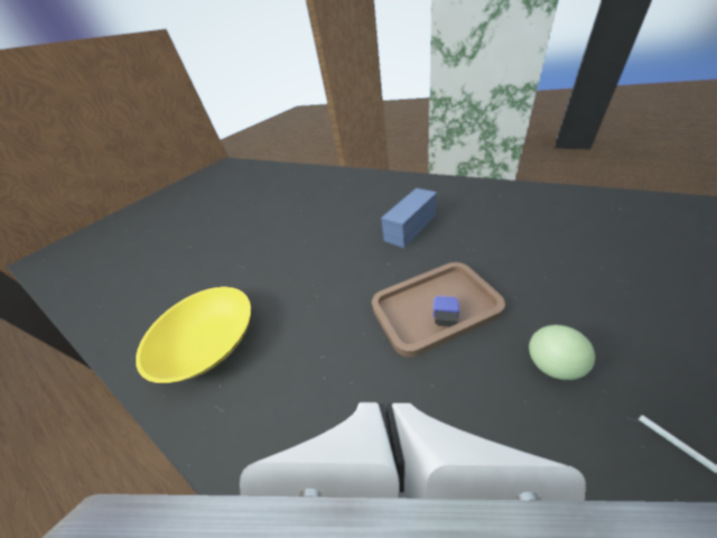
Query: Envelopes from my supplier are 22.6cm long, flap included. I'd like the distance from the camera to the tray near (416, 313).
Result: About 29.2cm.
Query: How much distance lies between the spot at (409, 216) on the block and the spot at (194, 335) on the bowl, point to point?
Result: Straight line: 31.4cm.
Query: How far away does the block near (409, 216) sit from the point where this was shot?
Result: The depth is 36.5cm.
